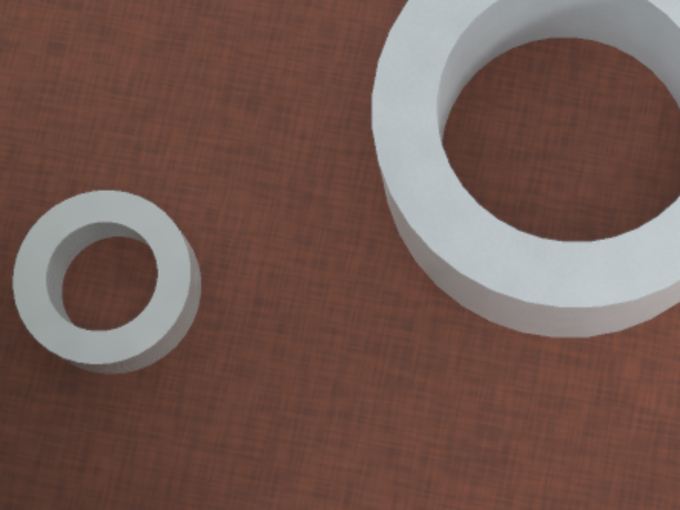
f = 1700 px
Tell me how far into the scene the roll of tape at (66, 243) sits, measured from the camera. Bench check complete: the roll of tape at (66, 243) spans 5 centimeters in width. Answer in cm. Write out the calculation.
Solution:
Physical size = 5.0 cm (given)
Opposite edges: (38, 340), (175, 225)
Size in the image = √((175 - 38)² + (340 - 225)²) = 179 px
Distance = focal length · physical size / size in the image = 1700 · 5.0 / 179 = 47.5 cm
